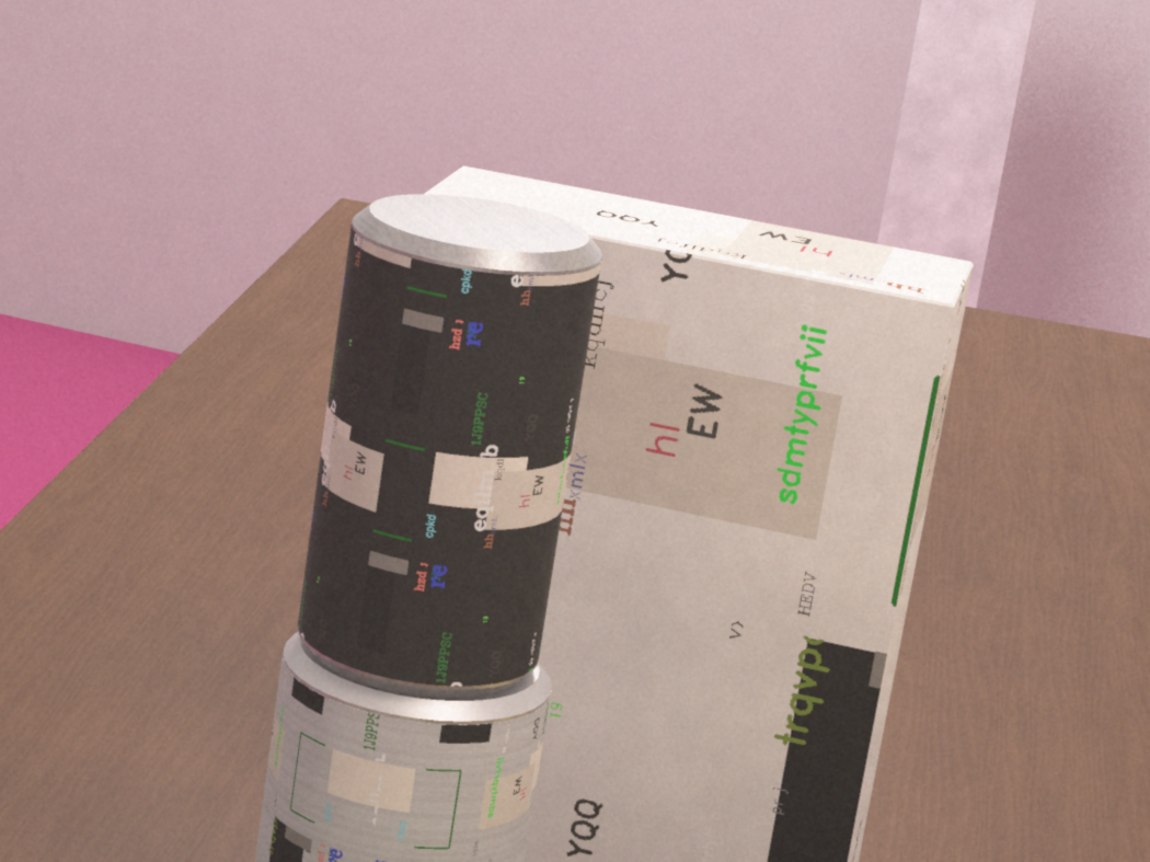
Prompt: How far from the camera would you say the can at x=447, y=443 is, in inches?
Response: 32.2 in

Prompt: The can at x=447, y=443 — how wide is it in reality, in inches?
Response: 2.6 in

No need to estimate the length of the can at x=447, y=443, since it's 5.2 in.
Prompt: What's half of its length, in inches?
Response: 2.6 in

